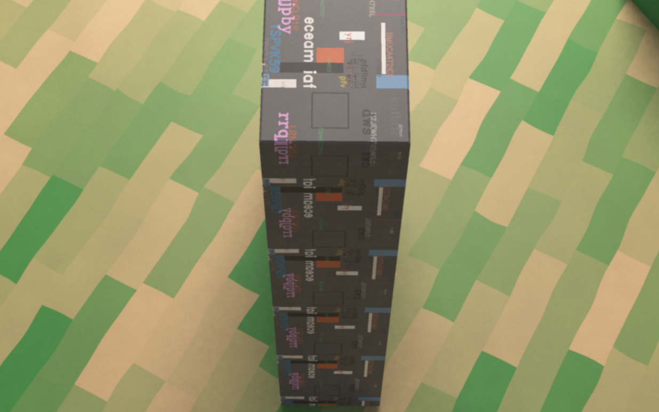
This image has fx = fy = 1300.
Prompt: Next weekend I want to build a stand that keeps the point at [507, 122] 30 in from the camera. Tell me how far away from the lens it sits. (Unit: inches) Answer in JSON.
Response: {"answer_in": 32}

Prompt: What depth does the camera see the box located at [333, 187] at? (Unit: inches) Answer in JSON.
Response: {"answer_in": 20}

